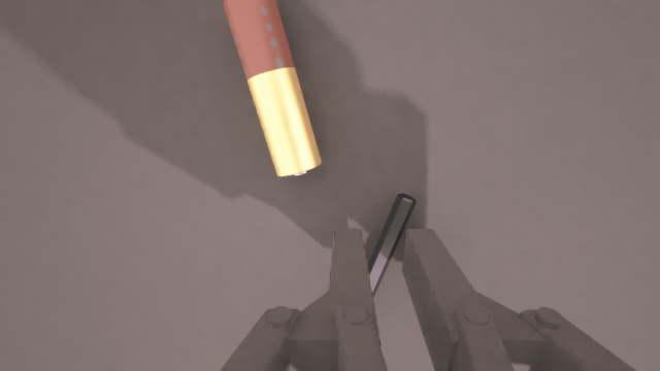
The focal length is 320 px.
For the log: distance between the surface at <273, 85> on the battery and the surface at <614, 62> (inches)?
3.5 inches

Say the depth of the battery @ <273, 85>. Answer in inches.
3.5 inches

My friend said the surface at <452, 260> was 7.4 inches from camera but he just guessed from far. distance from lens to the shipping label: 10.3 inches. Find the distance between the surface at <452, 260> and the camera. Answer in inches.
3.4 inches

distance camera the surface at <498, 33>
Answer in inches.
3.4 inches

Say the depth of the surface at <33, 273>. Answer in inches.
5.7 inches

